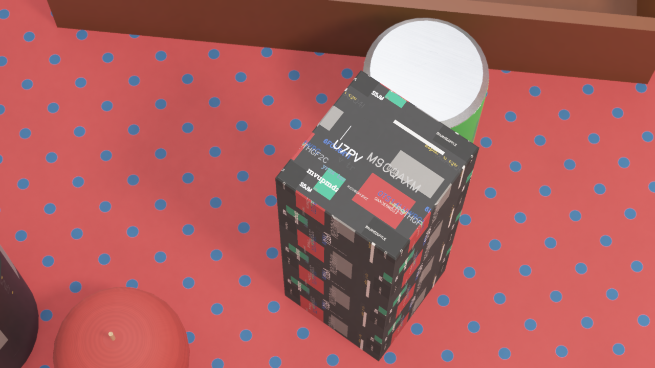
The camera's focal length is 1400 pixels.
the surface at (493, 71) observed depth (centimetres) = 93.9
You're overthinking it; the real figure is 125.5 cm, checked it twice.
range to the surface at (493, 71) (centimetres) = 125.5
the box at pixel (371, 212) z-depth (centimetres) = 91.3
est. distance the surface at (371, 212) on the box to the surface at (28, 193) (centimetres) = 41.4
